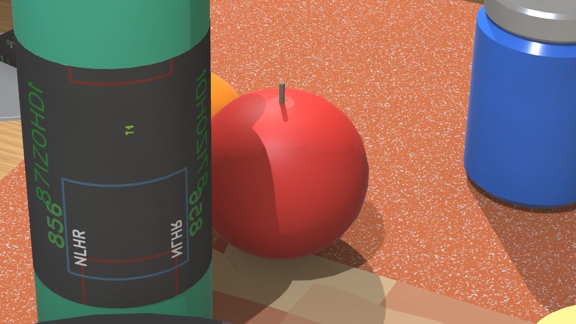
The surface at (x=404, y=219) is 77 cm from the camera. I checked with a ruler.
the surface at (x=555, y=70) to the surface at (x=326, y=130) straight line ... 12 cm
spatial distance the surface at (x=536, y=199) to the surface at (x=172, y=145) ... 24 cm
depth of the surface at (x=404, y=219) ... 77 cm
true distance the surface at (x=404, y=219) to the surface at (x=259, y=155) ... 11 cm
